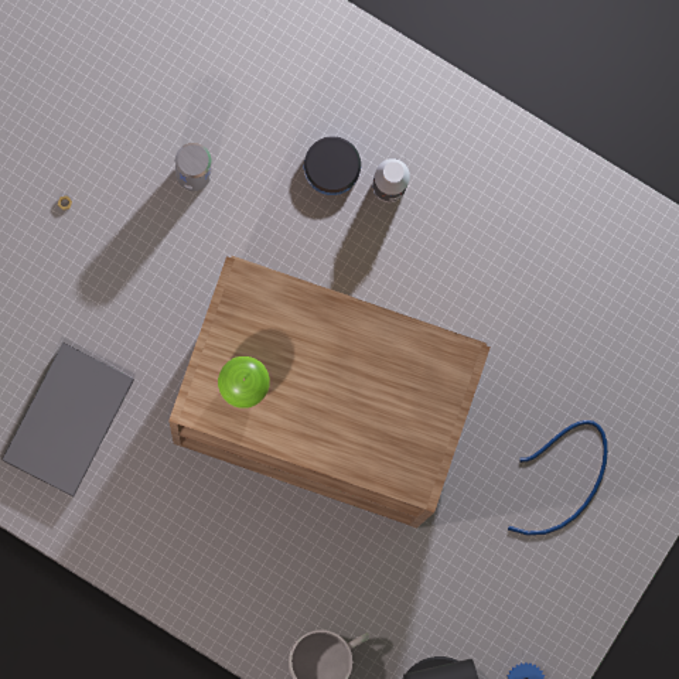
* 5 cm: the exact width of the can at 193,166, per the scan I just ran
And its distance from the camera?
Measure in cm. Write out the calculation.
True size = 5.0 cm, as given
Edge pixels: (176, 166), (211, 166)
Apparent size = 211 − 176 = 35 px
Focal length ≈ 3450 px
Depth = focal length × true size ÷ apparent size = 3450 × 5.0 ÷ 35 = 492.9 cm
